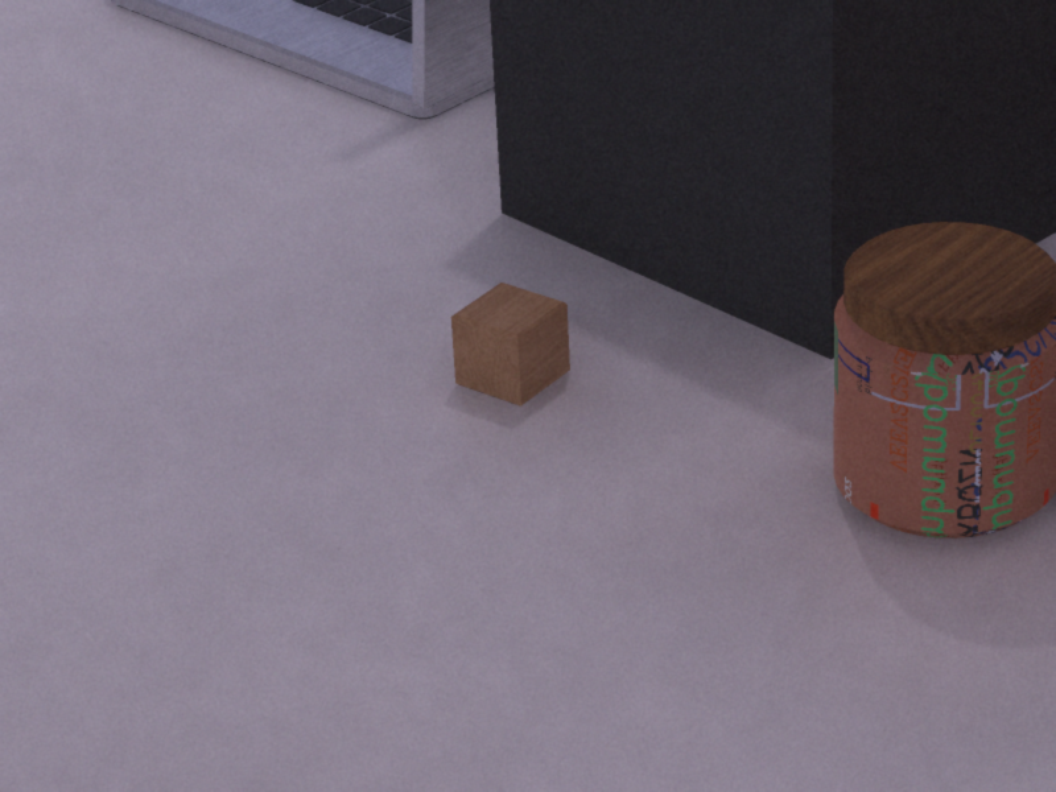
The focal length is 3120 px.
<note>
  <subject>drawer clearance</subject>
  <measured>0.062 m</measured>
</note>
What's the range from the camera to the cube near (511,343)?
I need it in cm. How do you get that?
True size ≈ 4.8 cm
Edge pixels: (454, 347), (568, 341)
Apparent size = √((568 − 454)² + (347 − 341)²) = 114 px
Depth = focal length × true size ÷ apparent size = 3120 × 4.8 ÷ 114 = 131.4 cm
